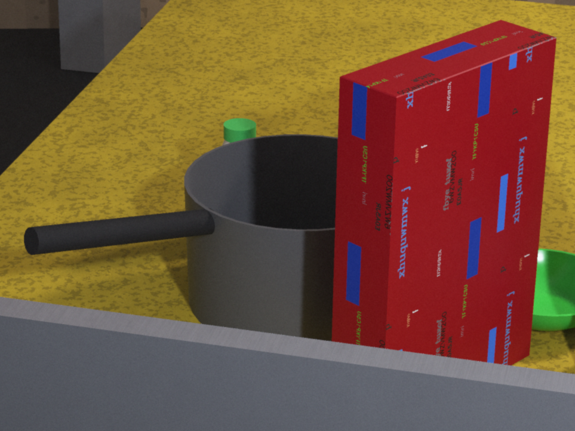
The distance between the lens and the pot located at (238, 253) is 1.43 meters.
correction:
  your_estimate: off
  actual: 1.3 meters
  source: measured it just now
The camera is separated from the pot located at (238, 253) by 1.3 meters.
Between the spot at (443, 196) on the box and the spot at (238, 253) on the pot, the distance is 0.19 meters.
